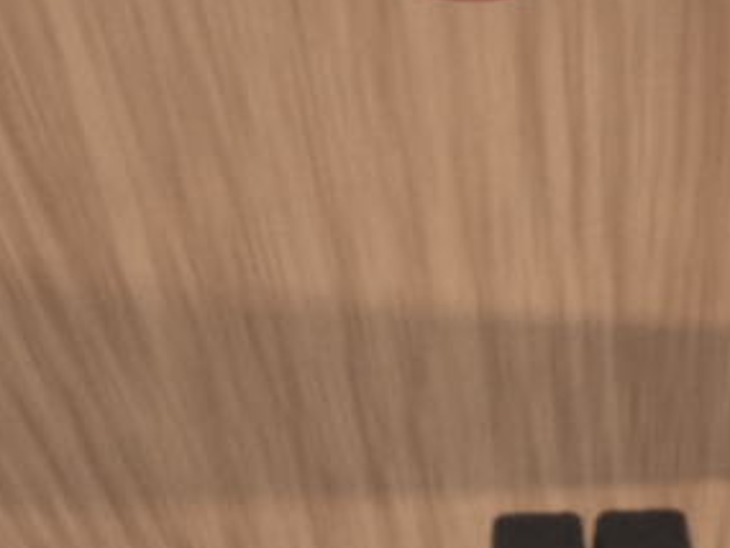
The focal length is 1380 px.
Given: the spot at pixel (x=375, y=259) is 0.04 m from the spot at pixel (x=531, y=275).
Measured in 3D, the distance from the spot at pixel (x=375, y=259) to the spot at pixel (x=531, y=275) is 0.04 m.
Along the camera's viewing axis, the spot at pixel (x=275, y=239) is 0.34 m out.
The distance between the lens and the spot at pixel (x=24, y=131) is 0.31 m.
